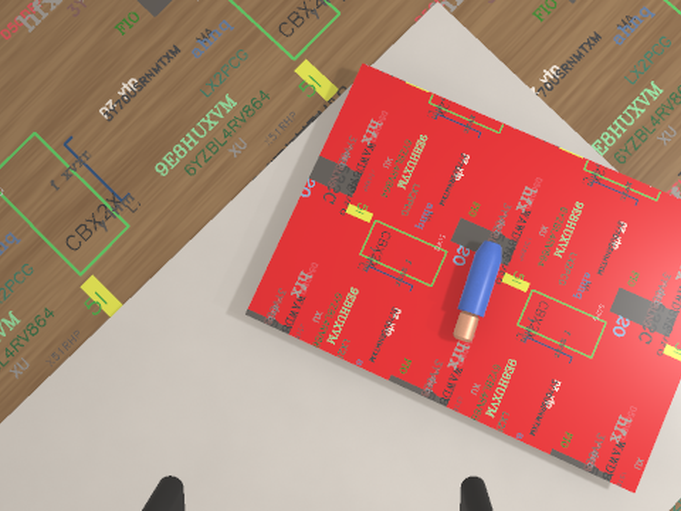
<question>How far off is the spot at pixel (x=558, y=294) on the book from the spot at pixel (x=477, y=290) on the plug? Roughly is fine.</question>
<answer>4 cm</answer>
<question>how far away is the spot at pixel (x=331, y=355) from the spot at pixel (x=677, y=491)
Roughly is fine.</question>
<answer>19 cm</answer>
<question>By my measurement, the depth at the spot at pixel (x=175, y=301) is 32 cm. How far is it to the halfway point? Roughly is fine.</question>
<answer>16 cm</answer>
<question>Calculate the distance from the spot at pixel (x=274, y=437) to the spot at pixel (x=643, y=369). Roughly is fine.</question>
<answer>19 cm</answer>
